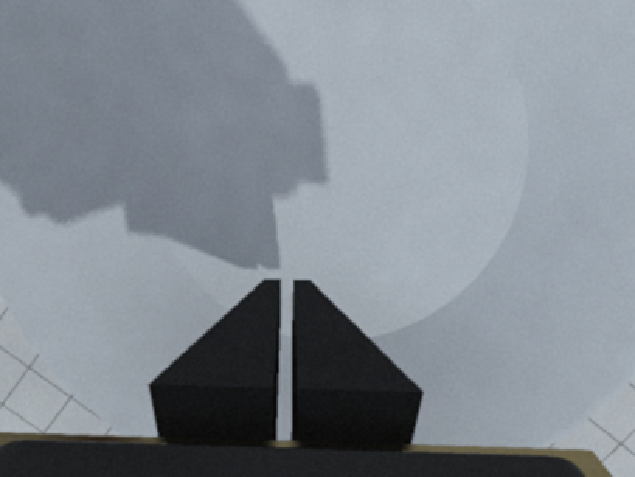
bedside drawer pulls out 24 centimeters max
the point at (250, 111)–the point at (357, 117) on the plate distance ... 3.5 centimeters
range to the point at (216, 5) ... 10.7 centimeters
